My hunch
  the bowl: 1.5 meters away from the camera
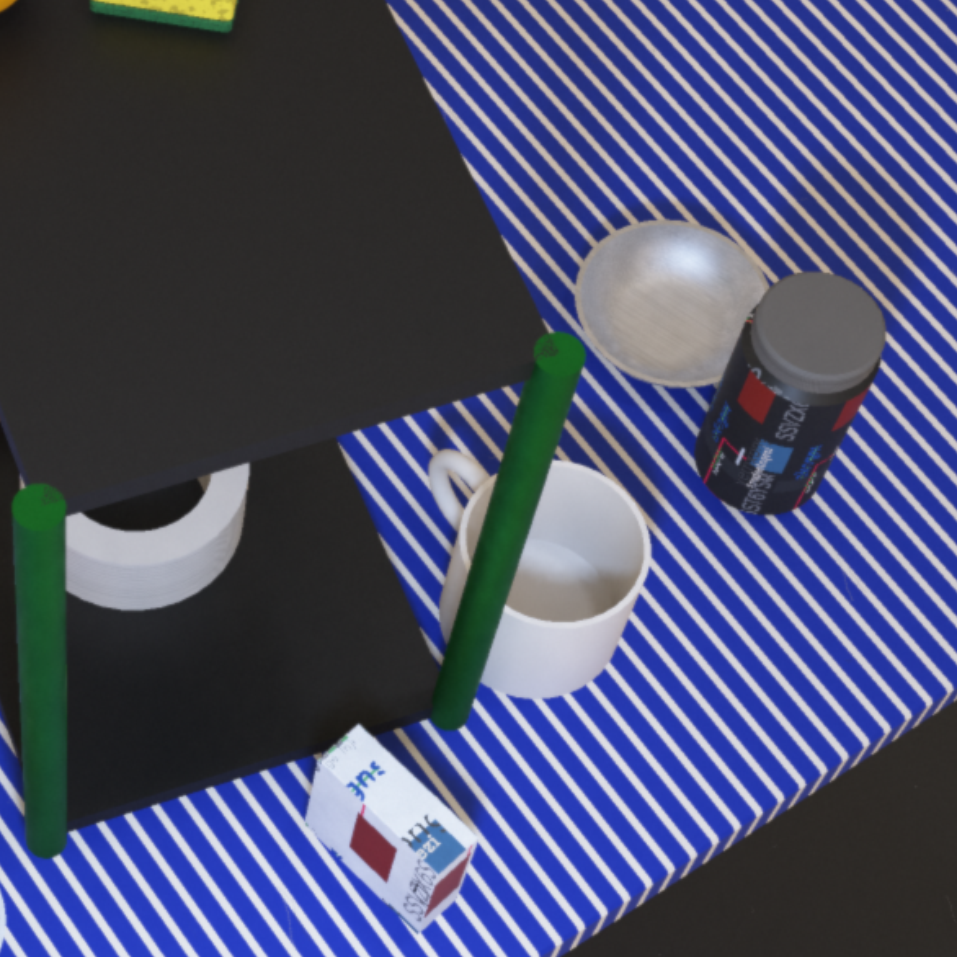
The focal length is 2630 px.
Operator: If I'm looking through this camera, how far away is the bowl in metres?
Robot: 1.39
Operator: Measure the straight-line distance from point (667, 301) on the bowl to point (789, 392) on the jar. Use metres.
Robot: 0.17
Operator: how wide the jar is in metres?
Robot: 0.06
